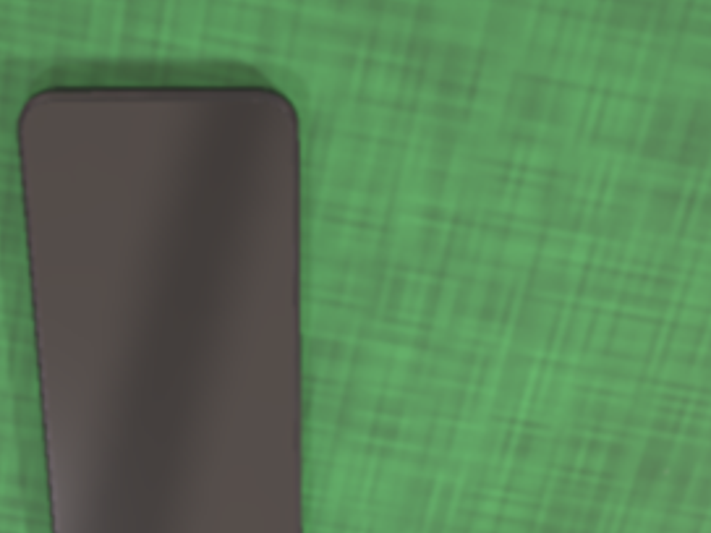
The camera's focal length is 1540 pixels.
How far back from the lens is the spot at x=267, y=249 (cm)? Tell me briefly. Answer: Around 41.4 cm.
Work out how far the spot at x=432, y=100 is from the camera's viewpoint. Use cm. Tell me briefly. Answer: Around 40.8 cm.
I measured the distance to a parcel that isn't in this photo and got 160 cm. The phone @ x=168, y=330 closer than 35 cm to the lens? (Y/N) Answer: N.
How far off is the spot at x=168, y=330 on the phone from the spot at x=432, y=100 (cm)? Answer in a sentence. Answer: That's roughly 9.5 cm.
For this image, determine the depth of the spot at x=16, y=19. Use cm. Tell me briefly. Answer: Somewhere near 39.7 cm.
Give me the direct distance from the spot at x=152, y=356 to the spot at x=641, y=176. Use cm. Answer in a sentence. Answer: The distance is about 14.2 cm.
